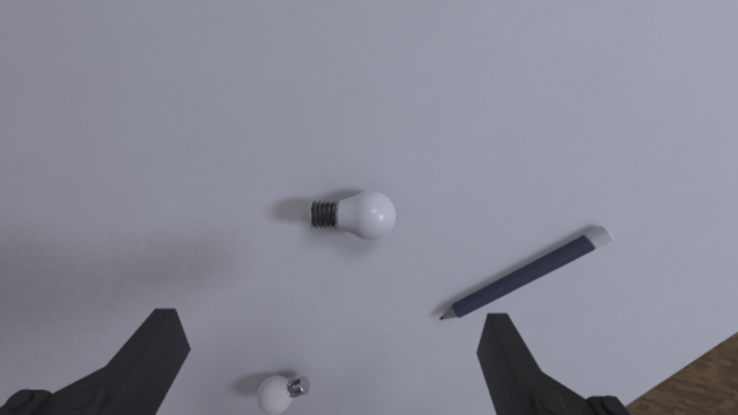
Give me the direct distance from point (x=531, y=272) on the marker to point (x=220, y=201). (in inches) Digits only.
8.3
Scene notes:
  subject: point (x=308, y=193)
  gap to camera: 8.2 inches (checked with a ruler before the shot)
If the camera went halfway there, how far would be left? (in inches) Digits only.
4.1
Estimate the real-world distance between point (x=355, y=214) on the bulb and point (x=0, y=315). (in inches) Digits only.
12.5
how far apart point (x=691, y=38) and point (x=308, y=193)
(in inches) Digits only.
8.4
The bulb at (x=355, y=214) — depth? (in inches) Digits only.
7.3
